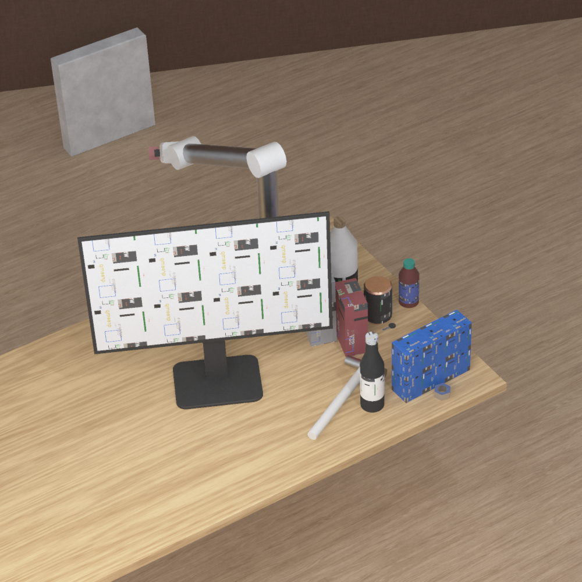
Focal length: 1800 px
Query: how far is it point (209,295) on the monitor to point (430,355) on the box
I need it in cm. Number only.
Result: 57
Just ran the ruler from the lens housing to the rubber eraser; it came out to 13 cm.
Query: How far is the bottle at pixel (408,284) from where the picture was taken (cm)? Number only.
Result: 472
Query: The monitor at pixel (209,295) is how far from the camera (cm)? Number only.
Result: 439
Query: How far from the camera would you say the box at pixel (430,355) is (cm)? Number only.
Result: 446
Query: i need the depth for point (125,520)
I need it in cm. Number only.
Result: 424
